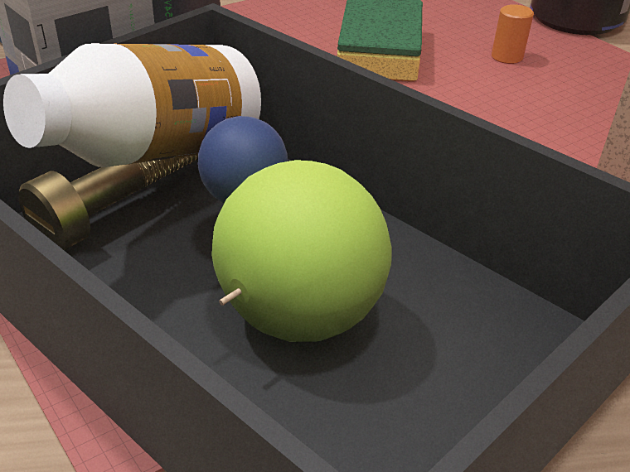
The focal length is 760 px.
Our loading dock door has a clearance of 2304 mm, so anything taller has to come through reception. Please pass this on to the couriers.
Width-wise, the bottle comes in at 53 mm.
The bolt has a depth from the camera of 385 mm.
